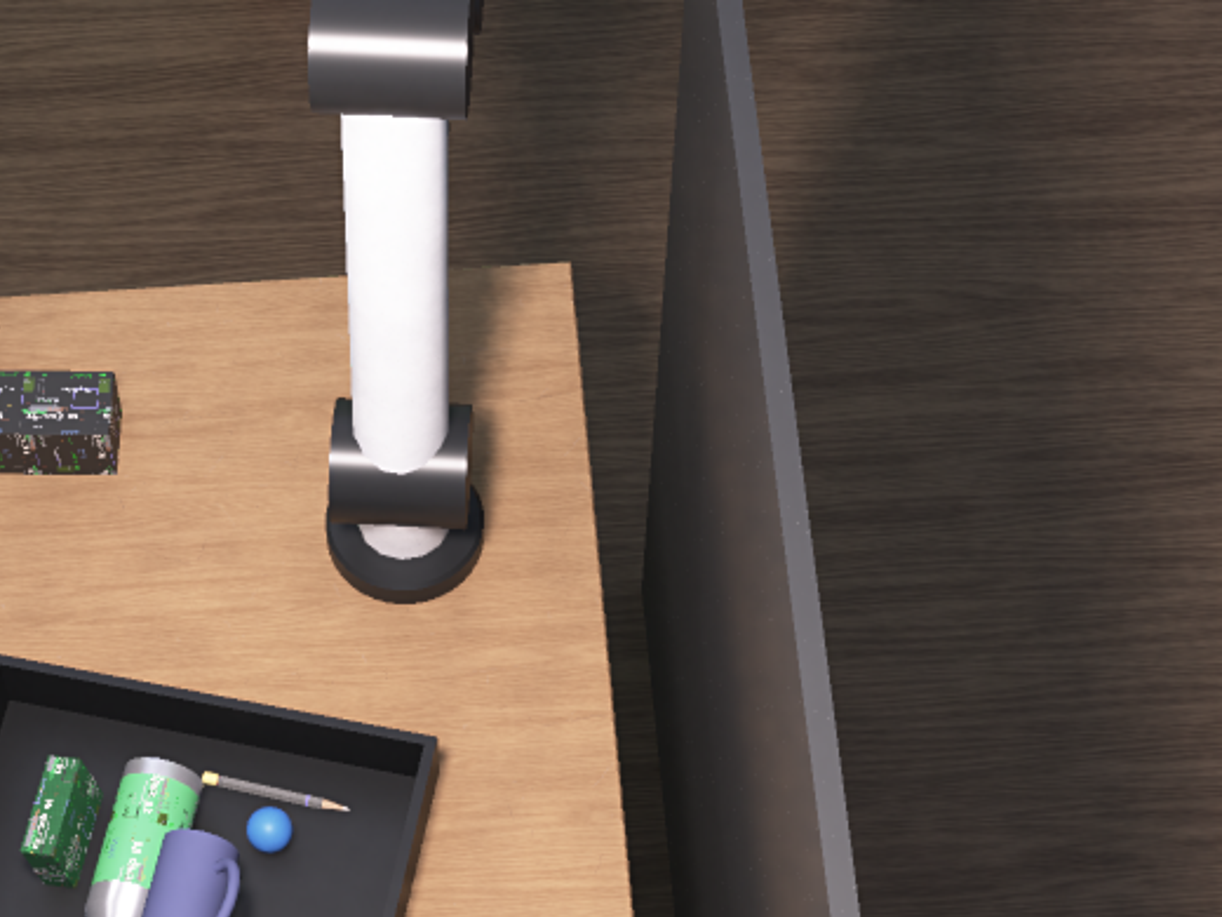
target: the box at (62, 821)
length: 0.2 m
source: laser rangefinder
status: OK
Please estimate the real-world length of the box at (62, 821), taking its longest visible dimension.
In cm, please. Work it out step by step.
Actual size ≈ 20.0 cm (from the question)
So the length is 20.0 cm.
